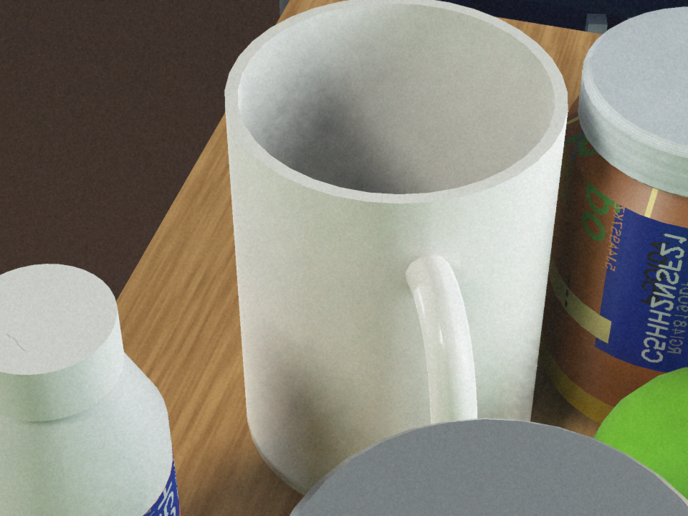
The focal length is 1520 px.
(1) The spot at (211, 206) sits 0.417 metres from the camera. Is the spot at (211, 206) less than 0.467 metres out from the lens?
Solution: Yes.
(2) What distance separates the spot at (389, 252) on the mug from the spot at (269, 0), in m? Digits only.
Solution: 2.083
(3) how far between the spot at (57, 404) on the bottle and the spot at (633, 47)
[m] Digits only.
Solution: 0.146
